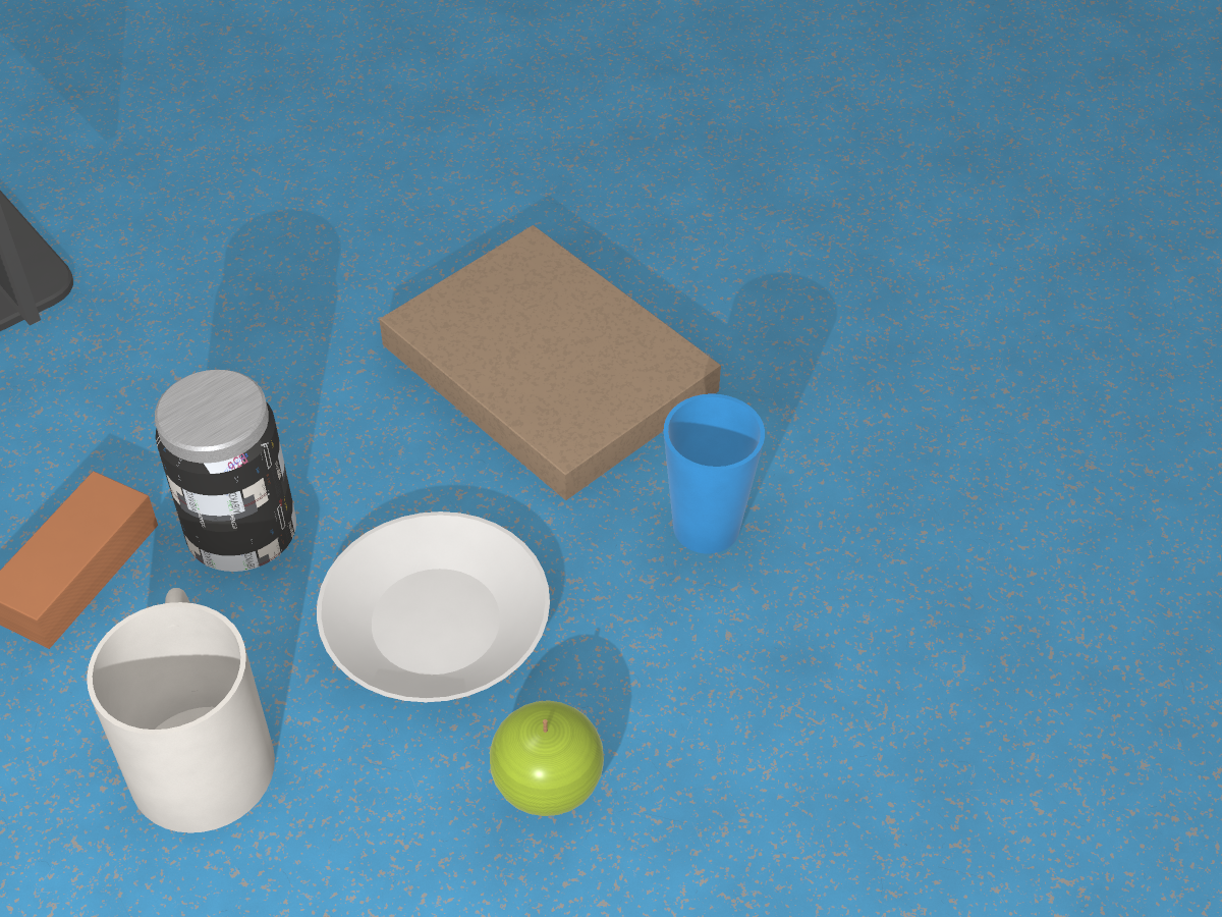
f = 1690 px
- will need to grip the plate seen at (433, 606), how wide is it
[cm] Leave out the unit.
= 14.8
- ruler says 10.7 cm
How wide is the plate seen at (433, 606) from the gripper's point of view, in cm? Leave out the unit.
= 10.7
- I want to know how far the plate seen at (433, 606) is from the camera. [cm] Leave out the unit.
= 80.1
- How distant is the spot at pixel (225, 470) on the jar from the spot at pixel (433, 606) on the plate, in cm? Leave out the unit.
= 11.8
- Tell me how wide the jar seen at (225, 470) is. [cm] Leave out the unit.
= 5.2
